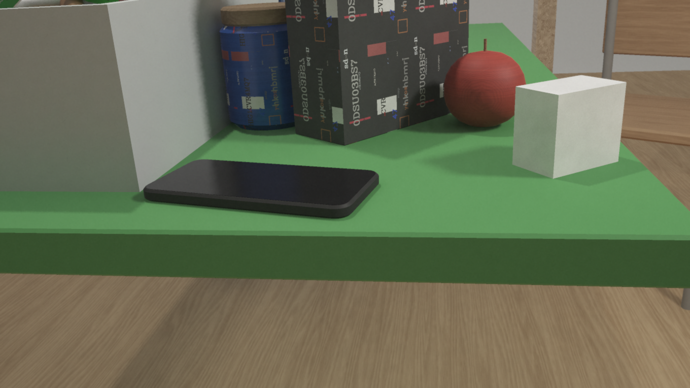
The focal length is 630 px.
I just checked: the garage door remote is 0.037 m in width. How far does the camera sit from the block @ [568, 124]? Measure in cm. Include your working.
True size ≈ 7.1 cm
Opposite edges: (514, 124), (621, 129)
Size in pixels = √((621 − 514)² + (129 − 124)²) = 107 px
Distance = focal length × true size ÷ size in pixels = 630 × 7.1 ÷ 107 = 41.8 cm
